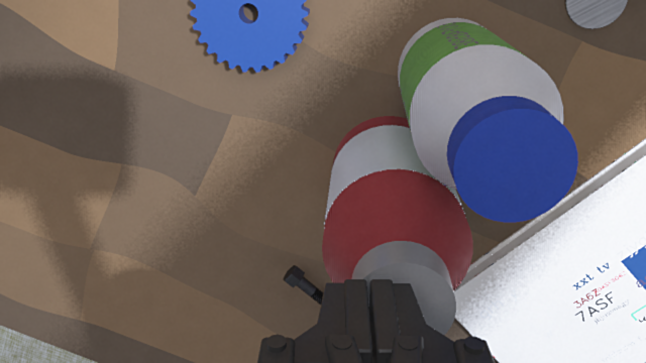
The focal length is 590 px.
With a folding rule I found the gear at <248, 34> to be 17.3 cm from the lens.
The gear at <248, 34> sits 17.3 cm from the camera.
